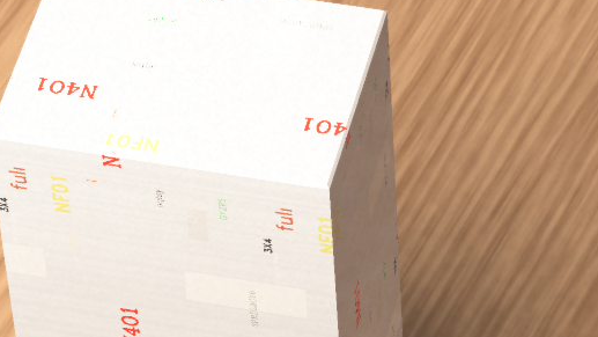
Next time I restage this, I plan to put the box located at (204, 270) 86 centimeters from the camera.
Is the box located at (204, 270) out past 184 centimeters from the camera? No
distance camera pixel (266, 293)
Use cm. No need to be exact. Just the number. 116
